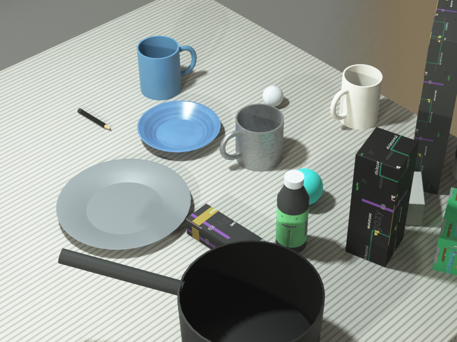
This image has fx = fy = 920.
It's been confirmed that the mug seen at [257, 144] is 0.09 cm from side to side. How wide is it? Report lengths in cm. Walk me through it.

0.09 cm can't be right, so I'll go by the picture.
Distance ≈ 157.4 cm
Endpoints: (235, 125), (282, 148)
Apparent span = √((282 − 235)² + (148 − 125)²) = 52 px
True span = distance × apparent span ÷ focal length = 157.4 × 52 ÷ 920 = 8.9 cm
